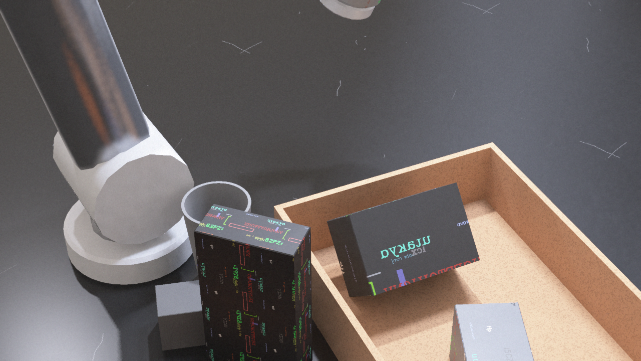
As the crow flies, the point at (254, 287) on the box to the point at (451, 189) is 242 mm.
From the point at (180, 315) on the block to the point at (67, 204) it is 271 mm.
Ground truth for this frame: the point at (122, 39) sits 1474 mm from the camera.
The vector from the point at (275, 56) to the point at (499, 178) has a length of 423 mm.
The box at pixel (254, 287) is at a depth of 911 mm.
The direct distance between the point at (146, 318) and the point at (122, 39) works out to 551 mm.
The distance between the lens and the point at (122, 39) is 1474 mm.
